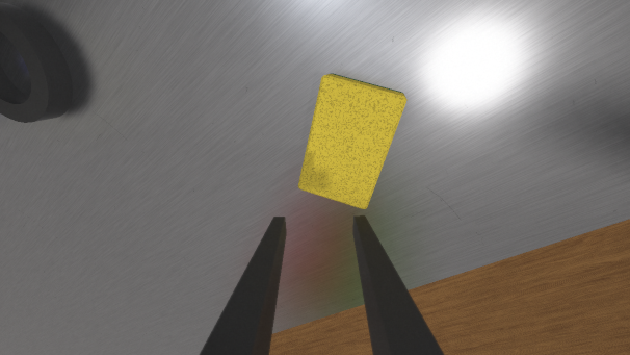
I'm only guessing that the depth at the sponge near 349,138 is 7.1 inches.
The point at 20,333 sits 23.6 inches from the camera.
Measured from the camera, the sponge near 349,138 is 8.5 inches away.
